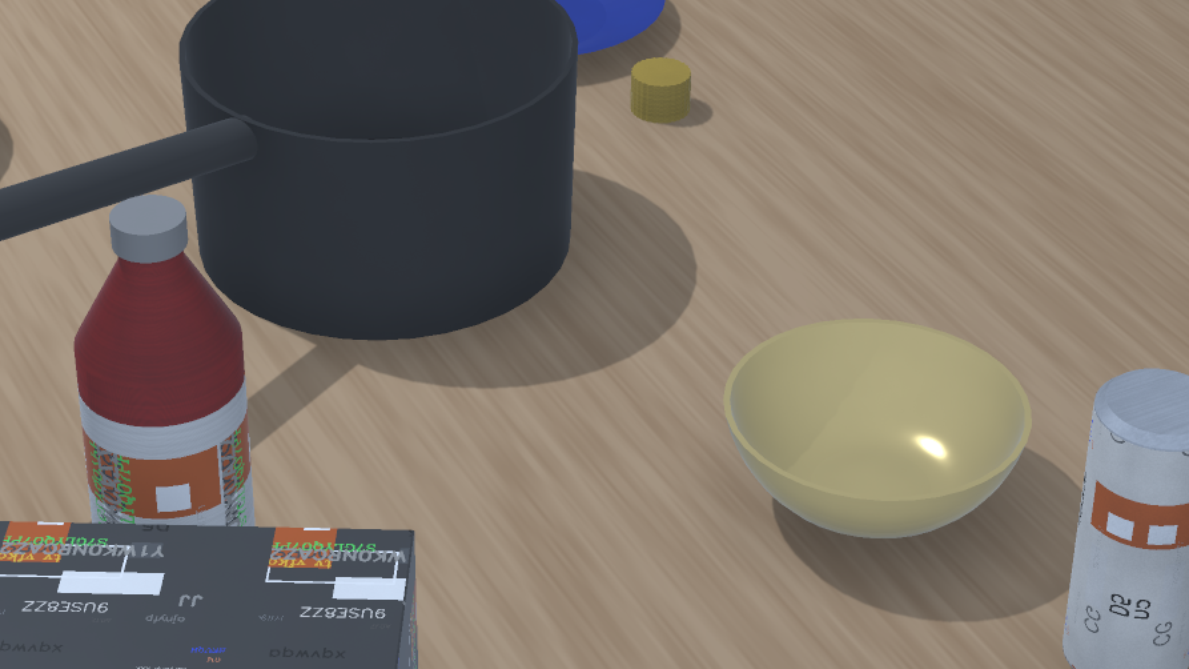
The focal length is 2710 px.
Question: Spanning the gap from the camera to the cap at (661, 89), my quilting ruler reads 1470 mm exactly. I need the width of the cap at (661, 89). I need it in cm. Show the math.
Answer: Depth = 147.0 cm (from the question)
Edge pixels: (631, 90), (690, 90)
Size in pixels = 690 - 631 = 59 px
True size = depth × size in pixels / focal length = 147.0 × 59 / 2710 = 3.2 cm
